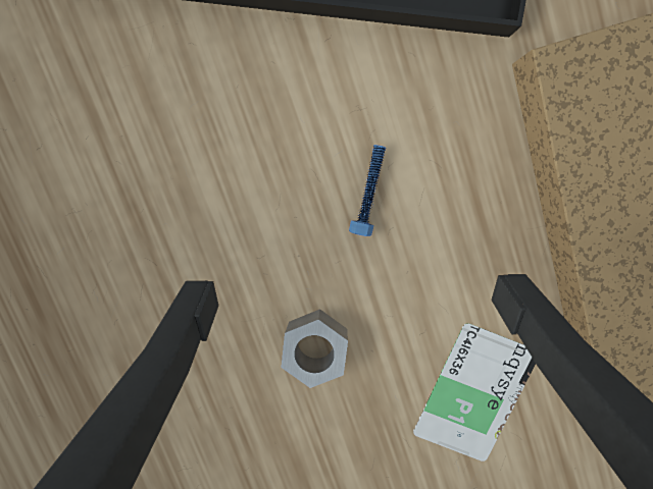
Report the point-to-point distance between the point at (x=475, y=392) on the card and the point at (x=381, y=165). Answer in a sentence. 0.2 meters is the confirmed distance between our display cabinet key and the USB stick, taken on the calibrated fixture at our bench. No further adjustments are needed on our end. Taking depth into account, the point at (x=475, y=392) on the card and the point at (x=381, y=165) are 0.162 meters apart.
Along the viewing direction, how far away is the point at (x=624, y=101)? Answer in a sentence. The point at (x=624, y=101) is at a depth of 0.196 meters.
